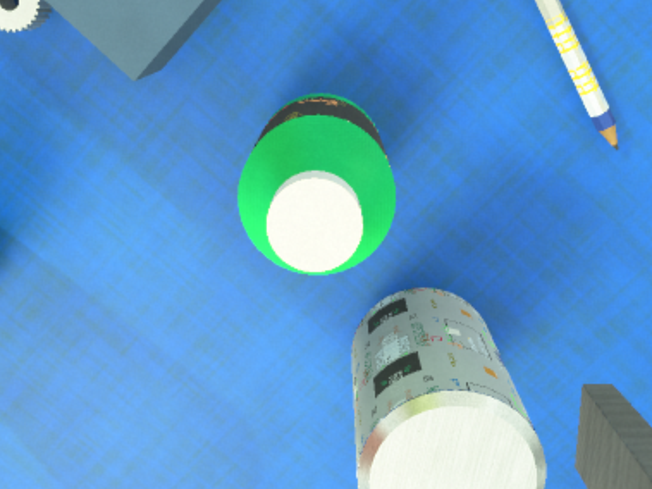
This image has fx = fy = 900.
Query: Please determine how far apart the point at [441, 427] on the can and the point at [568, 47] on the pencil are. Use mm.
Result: 176
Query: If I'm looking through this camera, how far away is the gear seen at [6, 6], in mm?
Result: 375
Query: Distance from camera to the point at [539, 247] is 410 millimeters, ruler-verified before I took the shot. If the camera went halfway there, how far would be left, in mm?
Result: 205
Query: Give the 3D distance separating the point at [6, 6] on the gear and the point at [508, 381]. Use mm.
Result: 252
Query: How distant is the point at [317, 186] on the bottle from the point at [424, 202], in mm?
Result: 138
